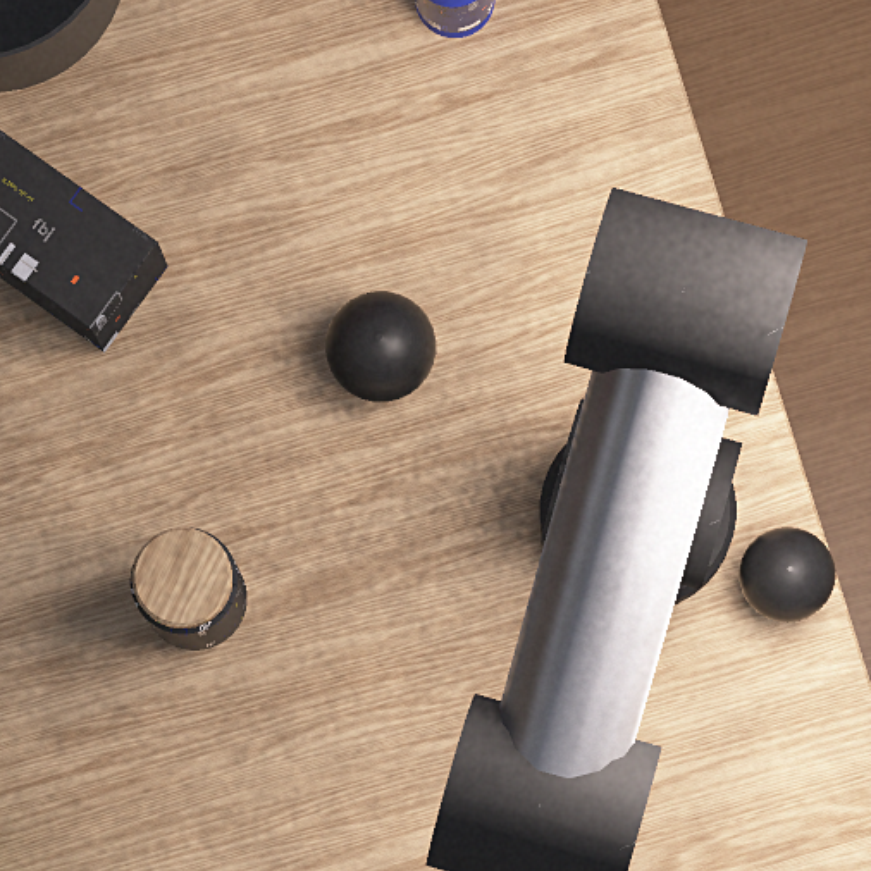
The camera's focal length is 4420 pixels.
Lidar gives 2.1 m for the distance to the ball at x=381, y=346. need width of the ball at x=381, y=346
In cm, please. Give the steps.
Distance from the camera ≈ 210.0 cm (your figure)
Edges: (326, 346), (434, 346)
Size in pixels = 434 - 326 = 108 px
Actual size = distance from the camera · size in pixels / focal length = 210.0 · 108 / 4420 = 5.1 cm
